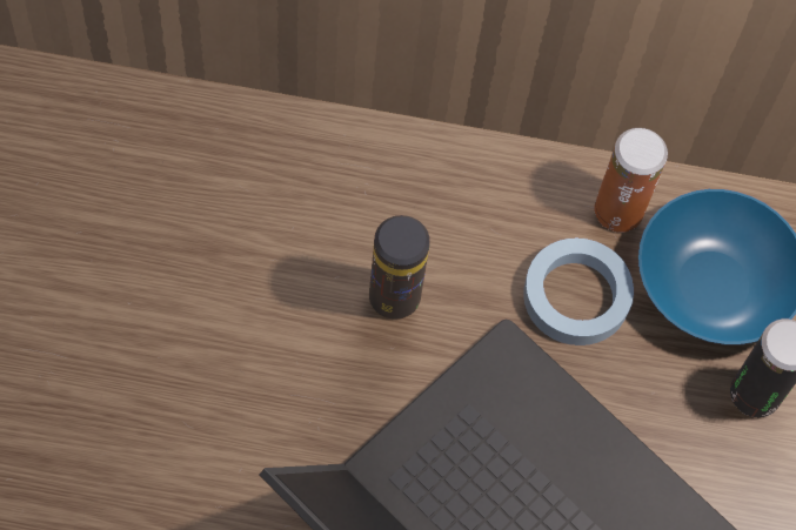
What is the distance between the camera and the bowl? 174 cm
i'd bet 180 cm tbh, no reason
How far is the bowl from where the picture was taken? 174 cm
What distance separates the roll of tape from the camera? 171 cm
